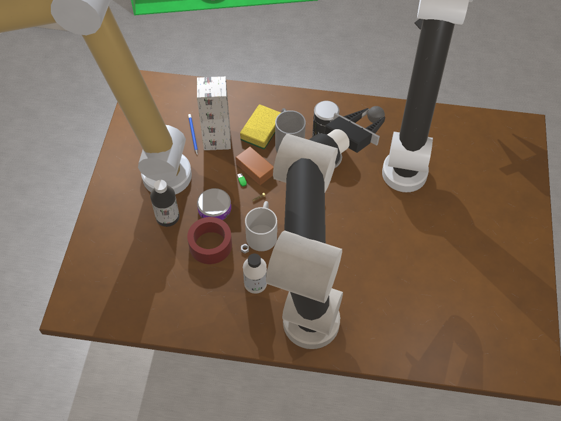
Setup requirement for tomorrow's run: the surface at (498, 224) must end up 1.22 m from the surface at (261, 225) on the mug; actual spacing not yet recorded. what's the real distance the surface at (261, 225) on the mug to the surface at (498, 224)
0.6 m
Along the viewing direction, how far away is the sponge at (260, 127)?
2 m
